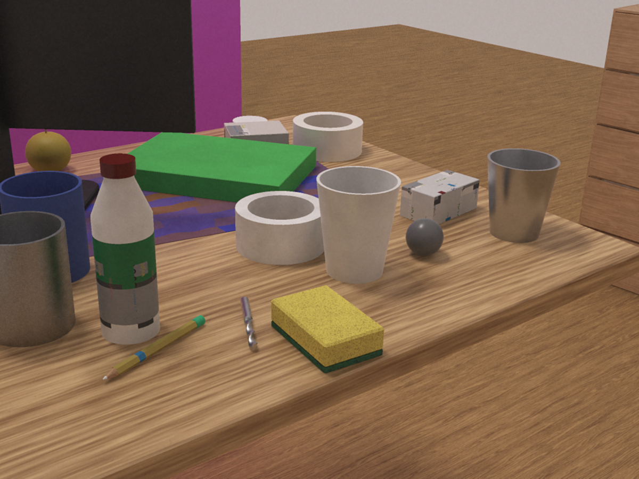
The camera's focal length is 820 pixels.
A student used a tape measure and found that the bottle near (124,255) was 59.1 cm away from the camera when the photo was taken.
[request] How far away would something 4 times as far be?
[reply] 236.4 cm
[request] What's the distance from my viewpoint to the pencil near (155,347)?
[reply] roughly 60.6 cm
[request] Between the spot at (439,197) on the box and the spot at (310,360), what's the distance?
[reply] roughly 29.5 cm
